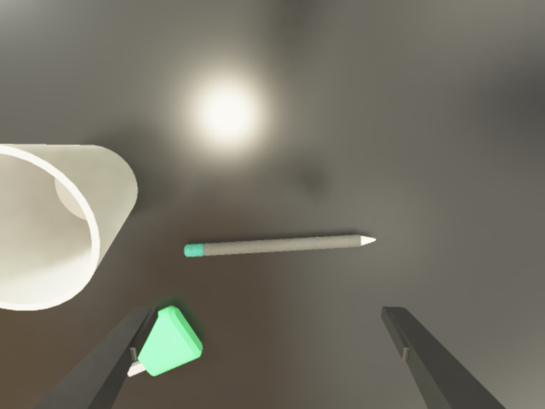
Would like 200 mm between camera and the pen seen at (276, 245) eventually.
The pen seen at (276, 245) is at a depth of 212 mm.
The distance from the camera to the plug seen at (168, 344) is 225 mm.
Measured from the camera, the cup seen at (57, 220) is 193 mm away.
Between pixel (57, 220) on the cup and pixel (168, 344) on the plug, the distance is 107 mm.
